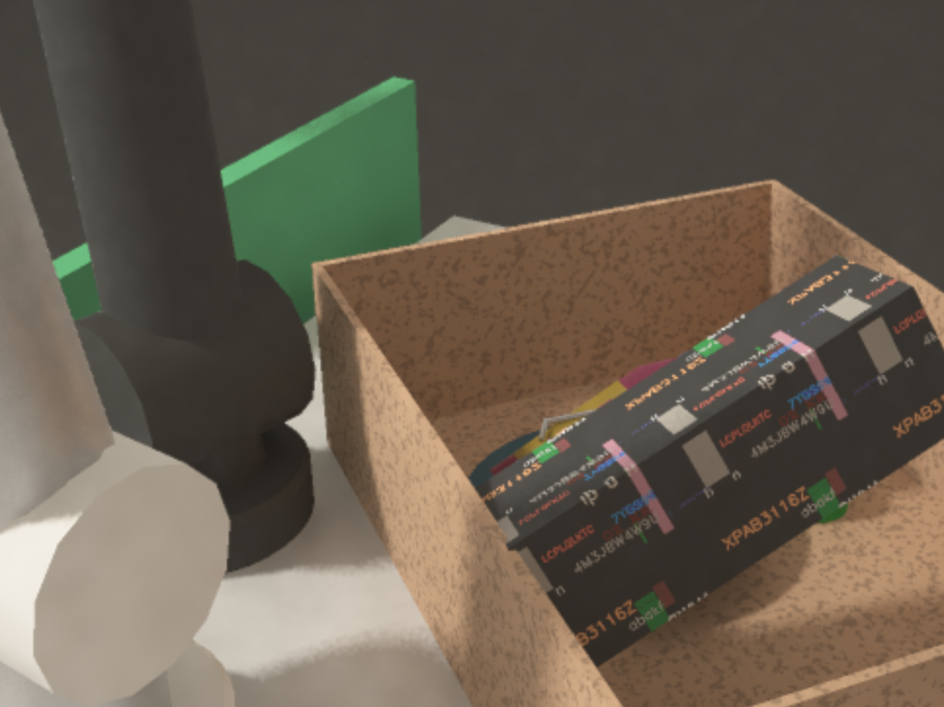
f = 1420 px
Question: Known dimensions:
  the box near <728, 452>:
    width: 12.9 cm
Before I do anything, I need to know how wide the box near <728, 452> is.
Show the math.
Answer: Physical size ≈ 12.9 cm (from the question)
No estimate is needed, so the answer is 12.9 cm.
